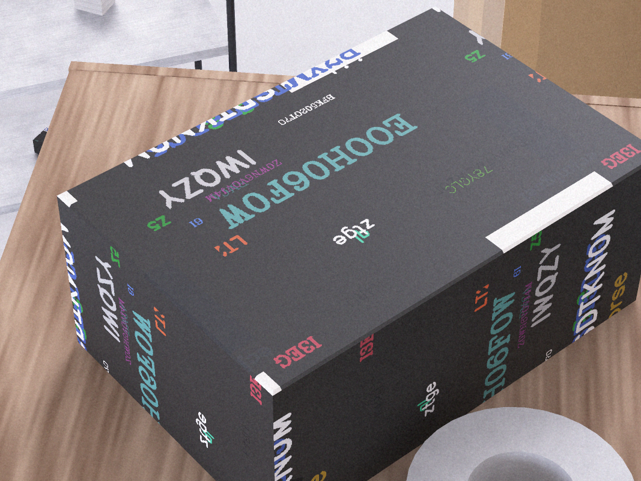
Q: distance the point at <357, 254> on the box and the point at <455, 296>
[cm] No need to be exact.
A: 3 cm
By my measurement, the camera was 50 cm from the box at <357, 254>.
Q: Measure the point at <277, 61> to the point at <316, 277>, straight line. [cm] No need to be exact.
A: 235 cm
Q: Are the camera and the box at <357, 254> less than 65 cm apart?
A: yes
